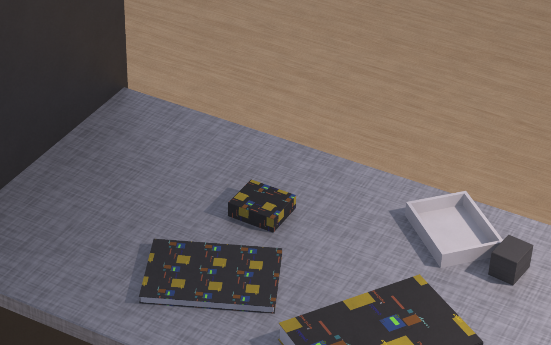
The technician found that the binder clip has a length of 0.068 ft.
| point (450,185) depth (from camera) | 12 ft |
